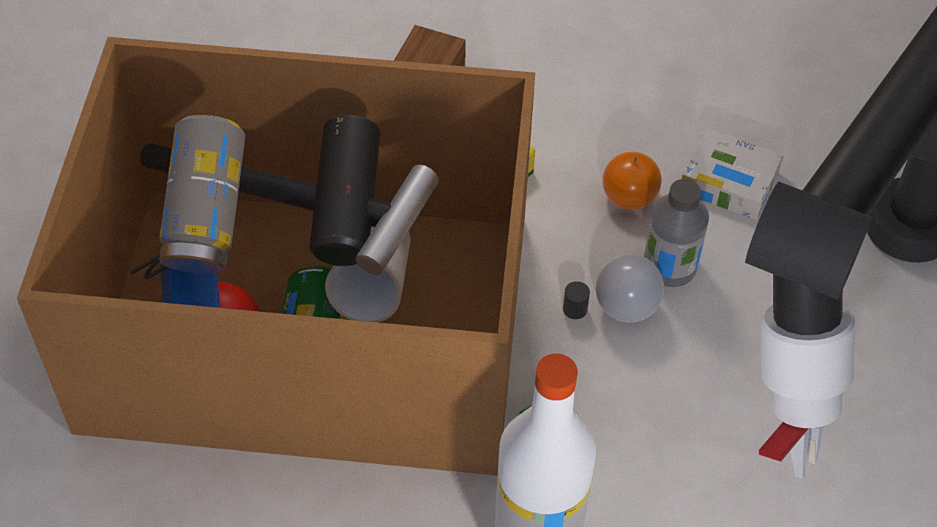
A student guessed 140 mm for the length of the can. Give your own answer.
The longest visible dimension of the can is 141 mm.
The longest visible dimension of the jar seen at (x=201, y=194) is 139 mm.
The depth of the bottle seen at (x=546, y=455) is 1117 mm.
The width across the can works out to 52 mm.
